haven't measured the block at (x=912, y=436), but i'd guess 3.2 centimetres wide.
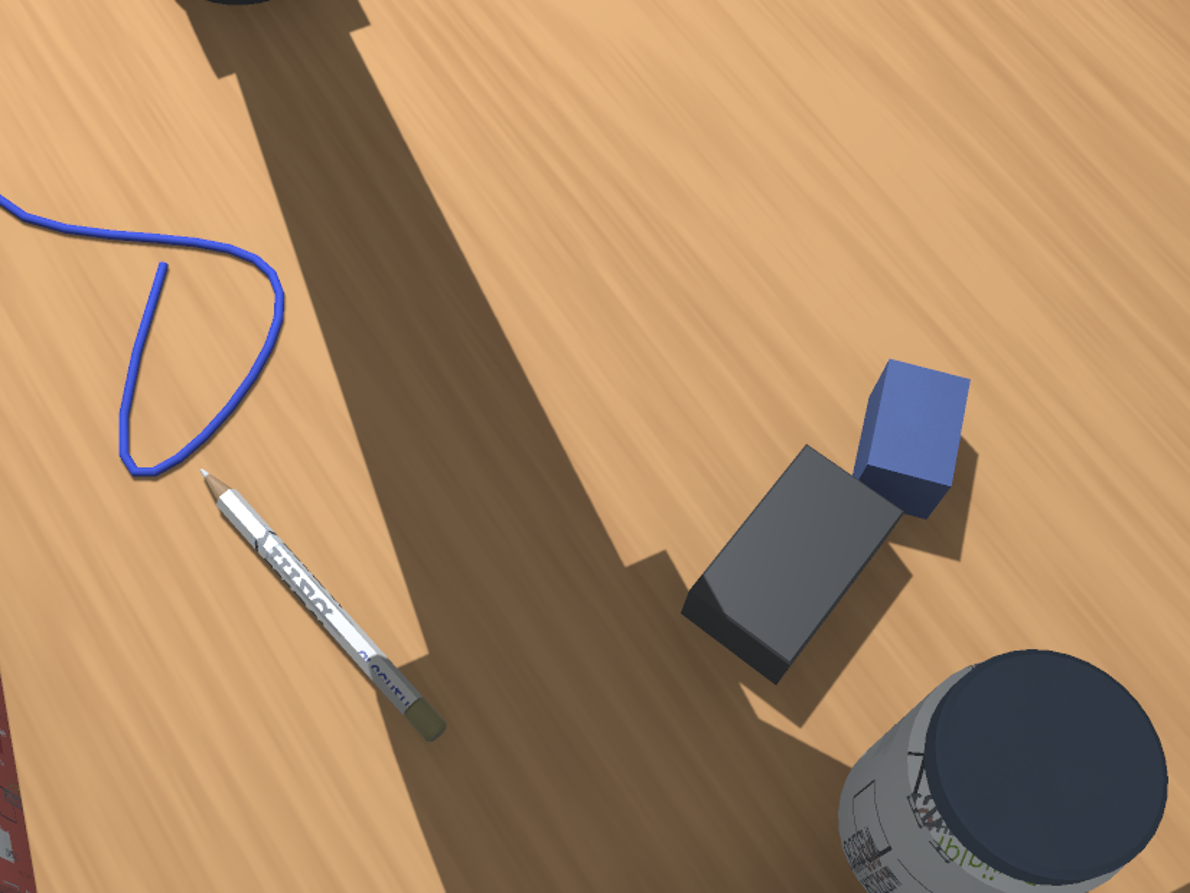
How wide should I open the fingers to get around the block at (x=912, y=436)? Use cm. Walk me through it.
Depth ~ 49.3 cm
Opposite edges: (863, 429), (956, 449)
Size in the image = sqrt((956 - 863)**2 + (449 - 429)**2) = 95 px
Focal length ~ 1410 px
True size = depth * size in the image / focal length = 49.3 * 95 / 1410 = 3.3 cm
